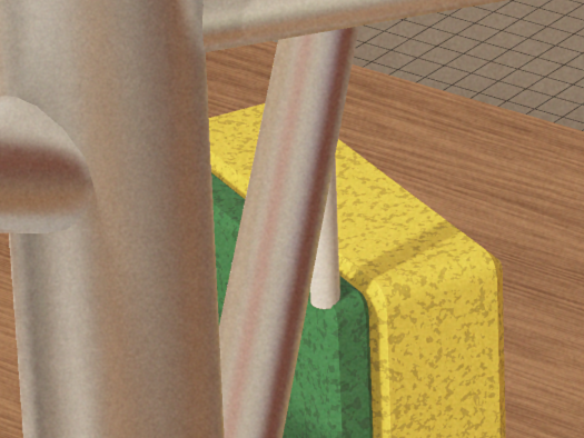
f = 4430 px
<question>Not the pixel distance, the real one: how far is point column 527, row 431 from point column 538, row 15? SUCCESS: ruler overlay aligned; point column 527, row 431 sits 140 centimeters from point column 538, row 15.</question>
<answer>I get 140 centimeters.</answer>
